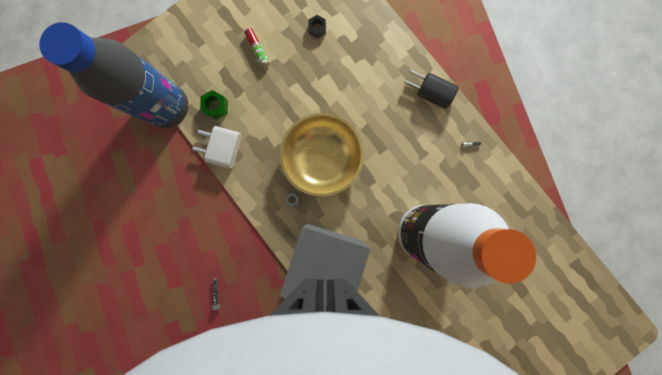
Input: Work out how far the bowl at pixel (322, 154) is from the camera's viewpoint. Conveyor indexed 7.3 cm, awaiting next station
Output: That's 36.5 cm.
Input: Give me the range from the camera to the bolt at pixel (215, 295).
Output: The camera is 35.9 cm from the bolt at pixel (215, 295).
